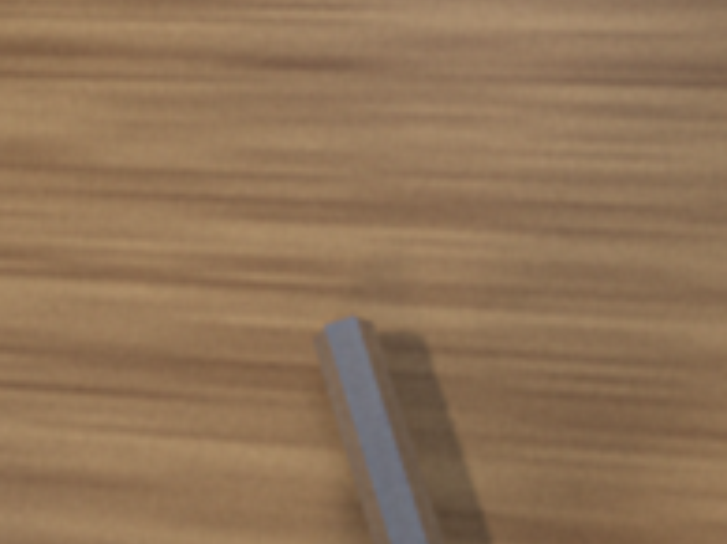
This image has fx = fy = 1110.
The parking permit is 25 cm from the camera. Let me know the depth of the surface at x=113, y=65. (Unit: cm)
19 centimetres
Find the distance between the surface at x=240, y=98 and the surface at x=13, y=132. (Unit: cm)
3.8 centimetres
